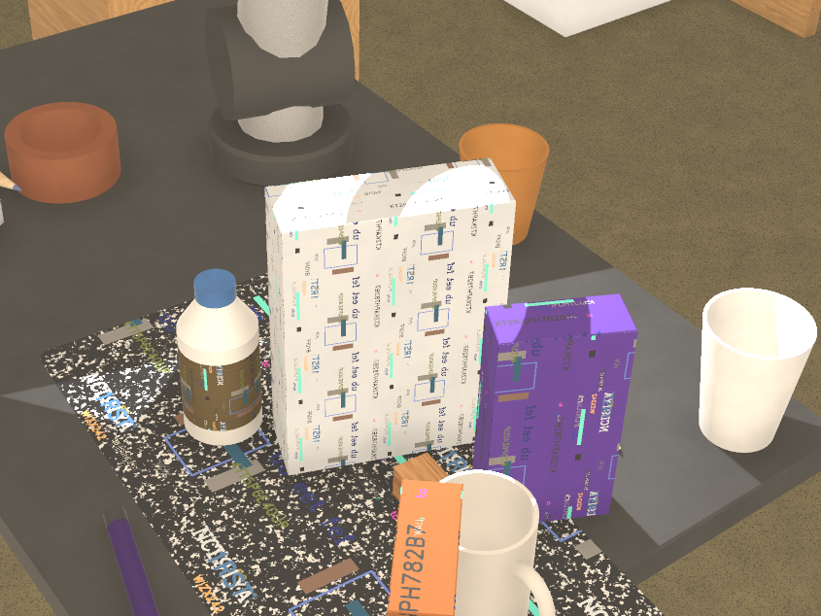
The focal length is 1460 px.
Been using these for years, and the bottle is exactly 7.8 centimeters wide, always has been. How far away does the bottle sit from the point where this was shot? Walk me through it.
Real span = 7.8 cm (as stated)
Edges: (179, 360), (259, 354)
Apparent span = sqrt((259 - 179)^2 + (360 - 354)^2) = 80 px
Depth = focal length * real span / apparent span = 1460 * 7.8 / 80 = 142.3 cm
